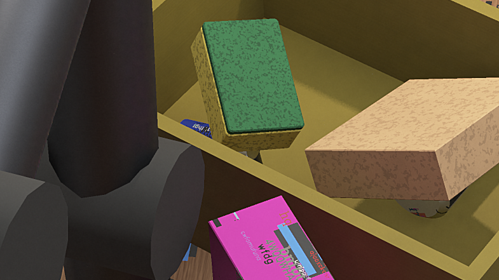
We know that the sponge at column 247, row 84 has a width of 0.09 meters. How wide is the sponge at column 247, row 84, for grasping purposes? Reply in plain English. The sponge at column 247, row 84 measures 0.09 meters across.
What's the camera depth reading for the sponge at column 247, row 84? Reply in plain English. The camera is separated from the sponge at column 247, row 84 by 1.97 meters.
